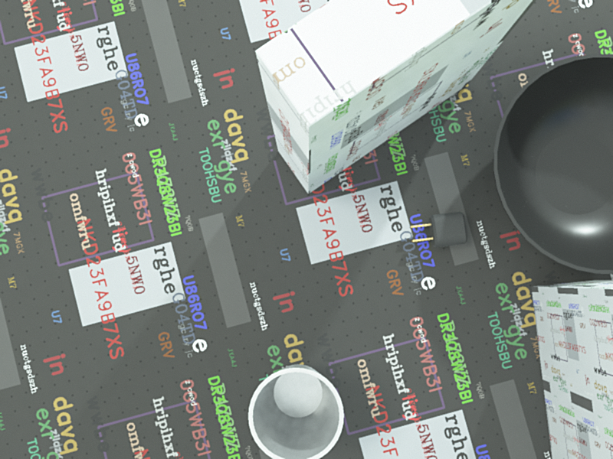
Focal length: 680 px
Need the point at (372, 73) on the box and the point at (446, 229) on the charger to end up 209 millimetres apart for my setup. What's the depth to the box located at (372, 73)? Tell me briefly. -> Approximately 351 millimetres.
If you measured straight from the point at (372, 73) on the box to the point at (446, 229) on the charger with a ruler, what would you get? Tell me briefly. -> roughly 278 millimetres
